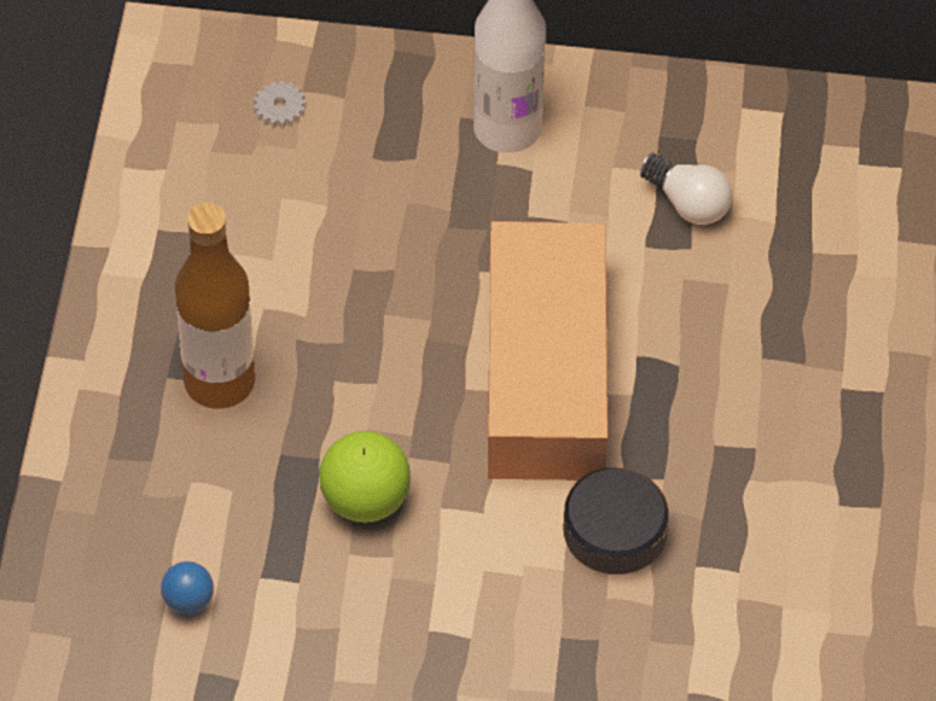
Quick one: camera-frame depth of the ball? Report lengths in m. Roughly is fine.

That's 3 m.

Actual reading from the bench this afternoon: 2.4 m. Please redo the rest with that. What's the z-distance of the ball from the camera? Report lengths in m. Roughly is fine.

Depth: 2.4 m.

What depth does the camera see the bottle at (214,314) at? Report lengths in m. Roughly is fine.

The camera is 2.4 m from the bottle at (214,314).

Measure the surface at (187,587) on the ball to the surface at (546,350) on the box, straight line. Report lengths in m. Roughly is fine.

It comes to 0.3 m.

